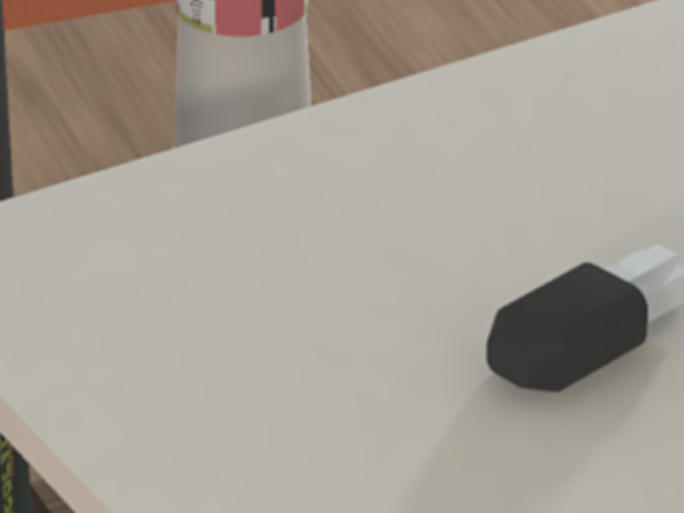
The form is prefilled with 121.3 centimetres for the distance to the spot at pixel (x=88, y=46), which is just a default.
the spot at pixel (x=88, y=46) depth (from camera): 124.3 centimetres.
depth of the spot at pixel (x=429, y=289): 70.2 centimetres.
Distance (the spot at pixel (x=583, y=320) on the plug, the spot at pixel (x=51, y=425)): 9.9 centimetres.
